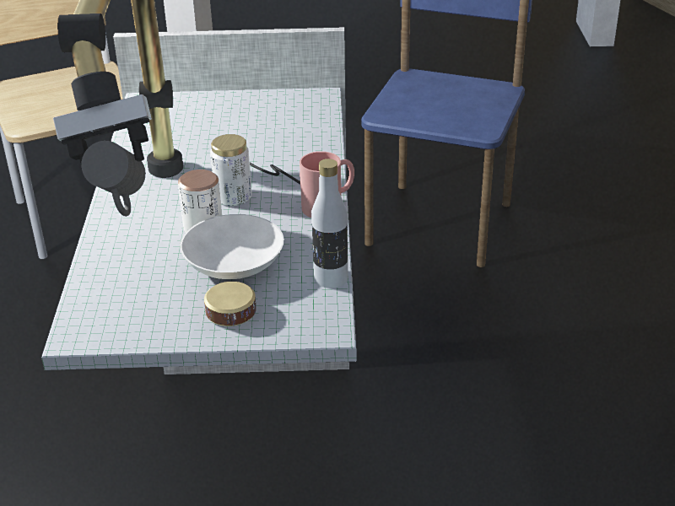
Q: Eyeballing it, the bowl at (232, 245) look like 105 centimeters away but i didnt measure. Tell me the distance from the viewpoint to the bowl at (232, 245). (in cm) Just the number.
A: 189
